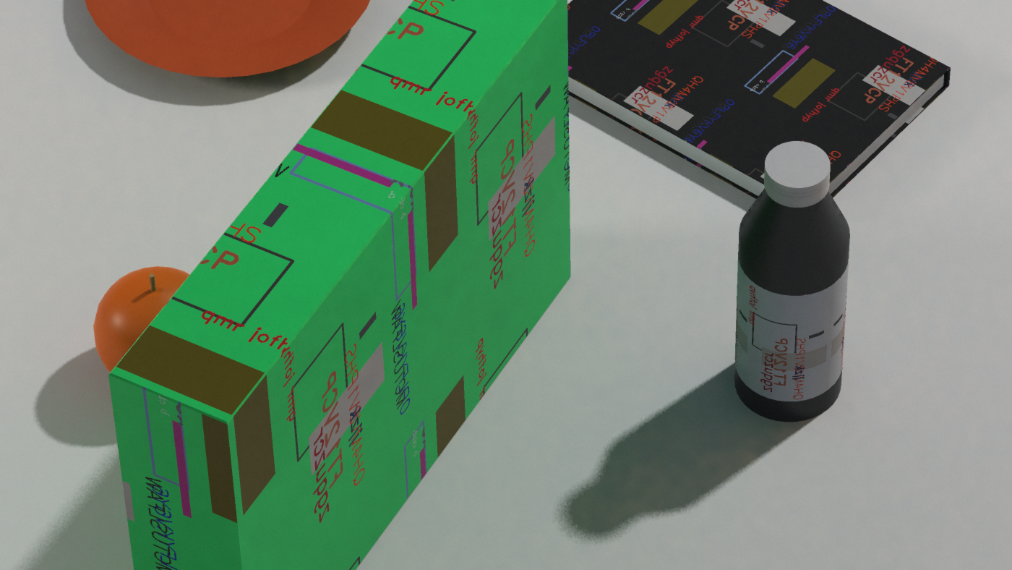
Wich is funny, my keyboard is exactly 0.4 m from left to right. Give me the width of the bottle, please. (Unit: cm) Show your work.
Distance from the camera ≈ 201.1 cm
Opposite edges: (737, 279), (846, 283)
Apparent span = √((846 - 737)² + (283 - 279)²) = 109 px
Focal length ≈ 4310 px
Physical span = distance from the camera · apparent span / focal length = 201.1 · 109 / 4310 = 5.1 cm
